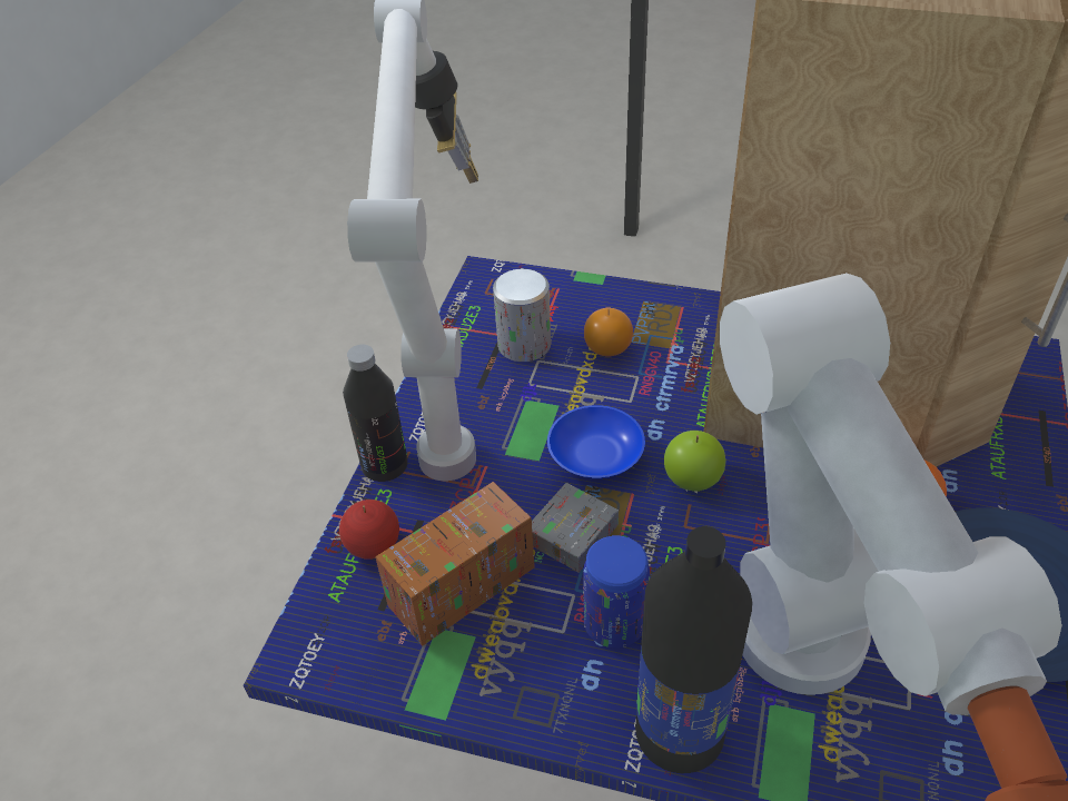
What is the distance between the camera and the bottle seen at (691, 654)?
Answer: 80.7cm.
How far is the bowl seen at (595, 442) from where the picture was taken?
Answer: 126cm.
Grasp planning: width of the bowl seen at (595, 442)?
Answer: 12cm.
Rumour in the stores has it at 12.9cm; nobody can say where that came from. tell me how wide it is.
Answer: 12cm.
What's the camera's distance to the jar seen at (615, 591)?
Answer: 98.2cm.
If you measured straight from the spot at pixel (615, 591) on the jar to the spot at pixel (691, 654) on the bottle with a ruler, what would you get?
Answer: 18.2cm.
